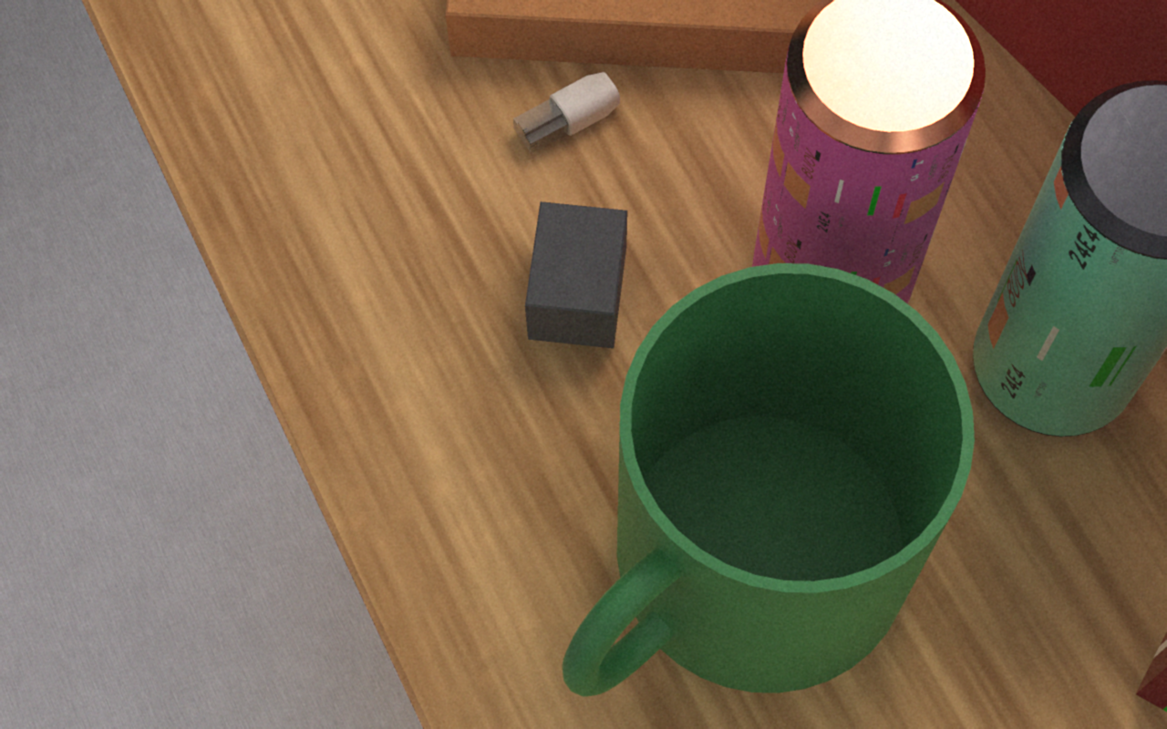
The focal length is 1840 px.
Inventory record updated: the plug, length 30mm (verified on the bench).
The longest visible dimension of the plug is 30mm.
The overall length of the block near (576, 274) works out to 36mm.
